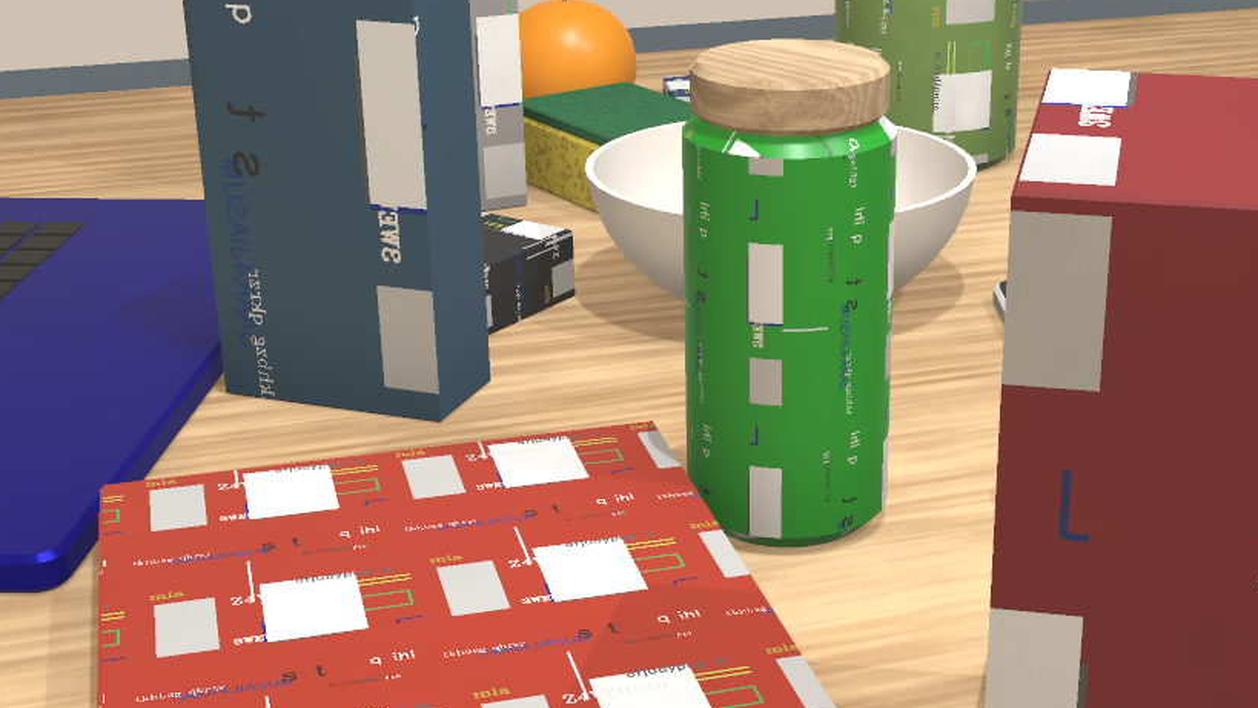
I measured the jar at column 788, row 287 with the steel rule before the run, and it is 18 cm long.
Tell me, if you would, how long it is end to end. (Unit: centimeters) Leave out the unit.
18
